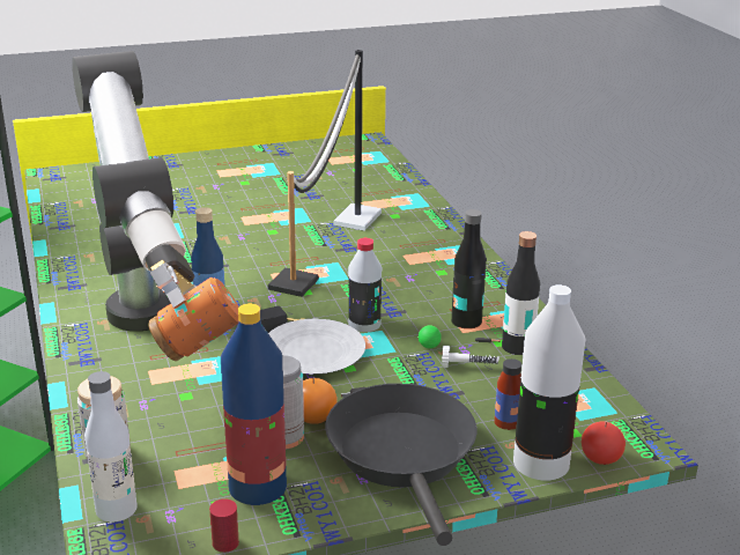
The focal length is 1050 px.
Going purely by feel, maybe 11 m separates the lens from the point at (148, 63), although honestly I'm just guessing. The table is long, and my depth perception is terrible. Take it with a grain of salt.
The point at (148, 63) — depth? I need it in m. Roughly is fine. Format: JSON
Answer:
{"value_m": 5.5}
